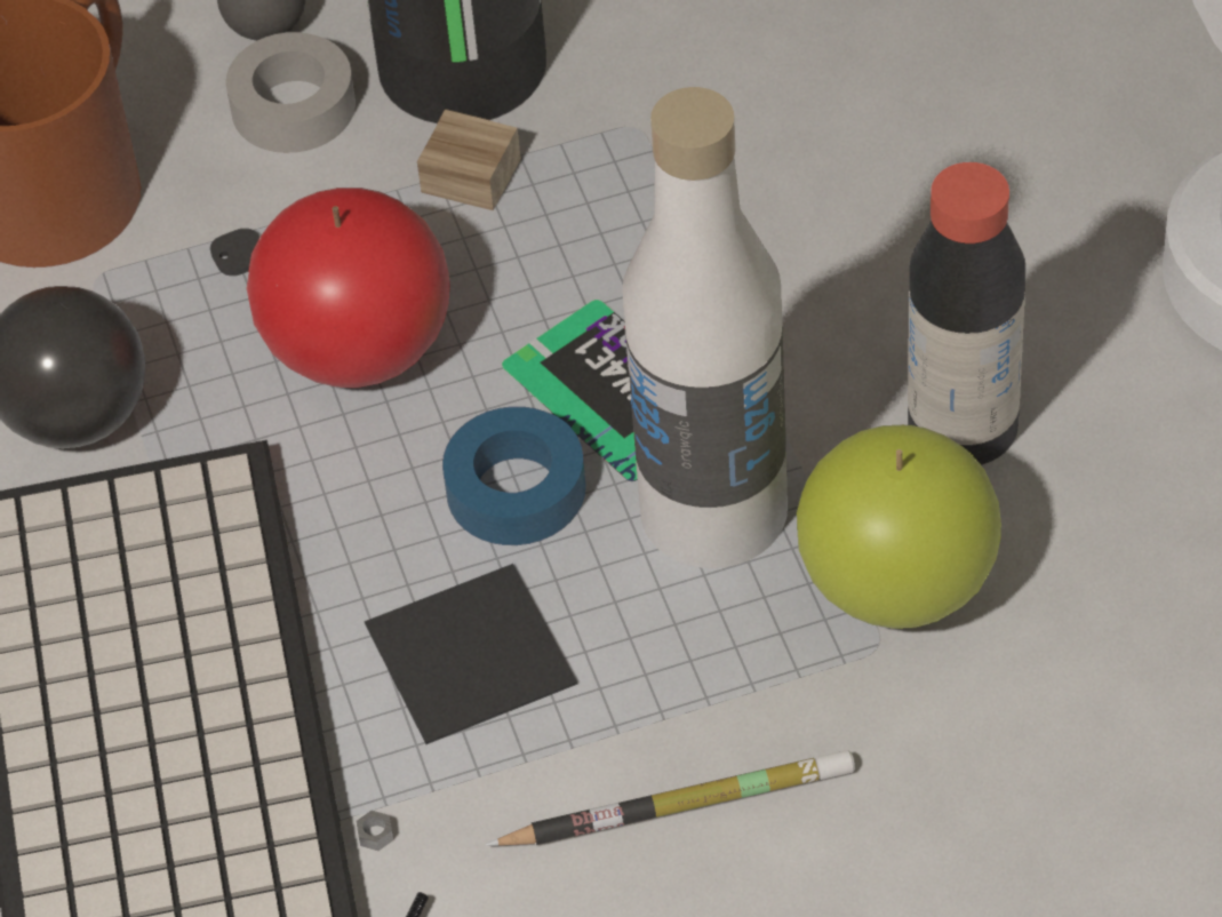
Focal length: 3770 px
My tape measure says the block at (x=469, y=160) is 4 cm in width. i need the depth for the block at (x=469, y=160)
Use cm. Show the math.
True size ≈ 4.0 cm (given)
Edge pixels: (424, 148), (512, 171)
Size in the image = √((512 − 424)² + (171 − 148)²) = 91 px
Distance from the camera = focal length × true size / size in the image = 3770 × 4.0 / 91 = 165.7 cm
